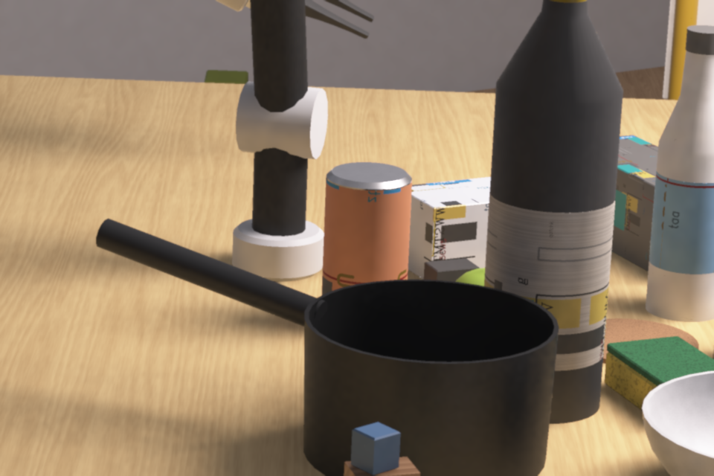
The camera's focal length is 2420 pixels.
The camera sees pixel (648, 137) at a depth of 8.1ft.
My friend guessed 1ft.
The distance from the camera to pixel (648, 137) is 8.1ft.
